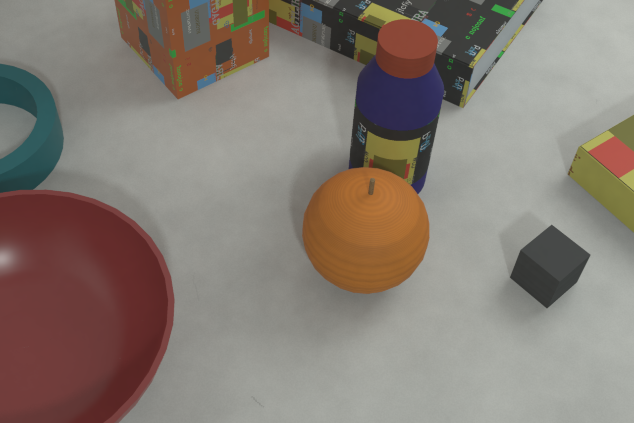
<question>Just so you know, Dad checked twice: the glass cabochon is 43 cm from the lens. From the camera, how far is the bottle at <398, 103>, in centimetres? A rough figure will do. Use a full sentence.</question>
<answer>Relative to the camera, the bottle at <398, 103> sits at a depth of 43 cm.</answer>
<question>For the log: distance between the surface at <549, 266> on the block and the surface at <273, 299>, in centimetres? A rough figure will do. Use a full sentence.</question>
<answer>Taking depth into account, the surface at <549, 266> on the block and the surface at <273, 299> are 14 cm apart.</answer>
